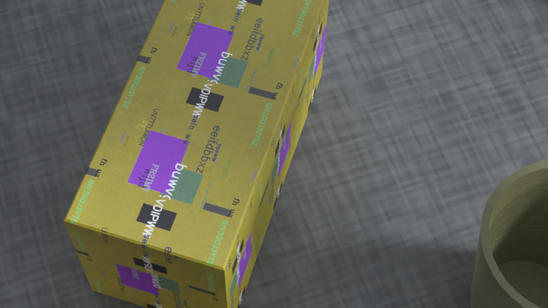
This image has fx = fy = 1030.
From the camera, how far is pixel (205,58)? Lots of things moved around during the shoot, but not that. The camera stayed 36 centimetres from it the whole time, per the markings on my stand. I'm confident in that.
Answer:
36 centimetres, as you mentioned.
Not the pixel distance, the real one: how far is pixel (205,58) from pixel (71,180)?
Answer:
8.8 centimetres
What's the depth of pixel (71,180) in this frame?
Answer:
Depth: 41.1 centimetres.
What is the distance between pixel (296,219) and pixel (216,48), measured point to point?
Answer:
It comes to 8.1 centimetres.
